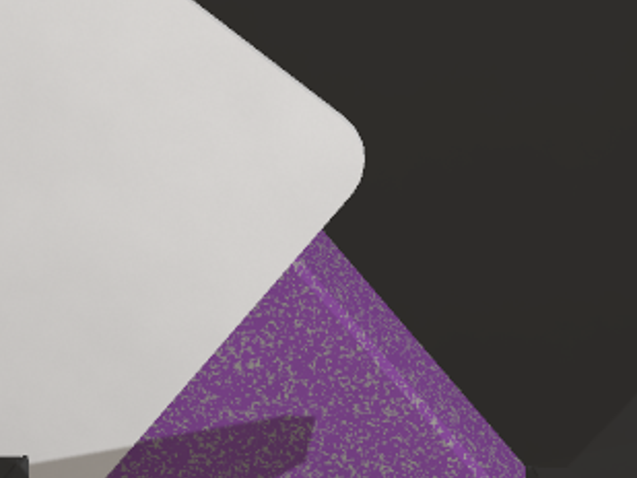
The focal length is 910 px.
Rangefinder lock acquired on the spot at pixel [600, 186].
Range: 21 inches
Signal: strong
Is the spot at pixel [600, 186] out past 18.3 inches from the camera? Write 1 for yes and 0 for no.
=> 1
